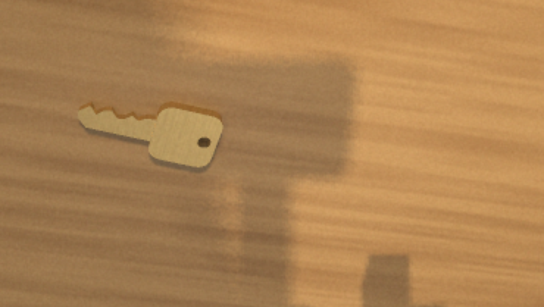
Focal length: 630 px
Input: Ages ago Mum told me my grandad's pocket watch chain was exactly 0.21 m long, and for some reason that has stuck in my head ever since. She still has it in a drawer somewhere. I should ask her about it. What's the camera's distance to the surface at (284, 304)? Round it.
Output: 0.24 m
